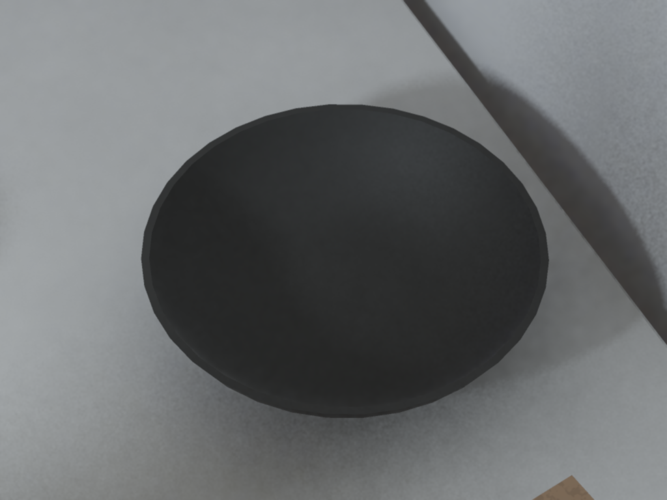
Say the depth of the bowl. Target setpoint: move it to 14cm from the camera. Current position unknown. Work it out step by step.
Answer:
Real size ≈ 15.0 cm
Edges: (141, 261), (548, 261)
Size in pixels = 548 - 141 = 407 px
Focal length ≈ 1520 px
Distance from the camera = focal length × real size / size in pixels = 1520 × 15.0 / 407 = 56.0 cm
